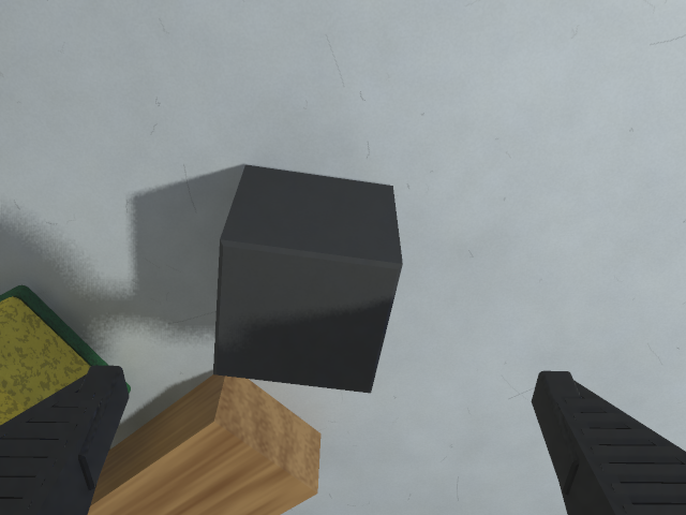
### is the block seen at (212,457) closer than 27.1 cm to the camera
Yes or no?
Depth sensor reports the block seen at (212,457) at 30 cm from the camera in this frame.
no

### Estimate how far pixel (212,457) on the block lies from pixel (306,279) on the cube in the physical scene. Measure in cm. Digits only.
13.5

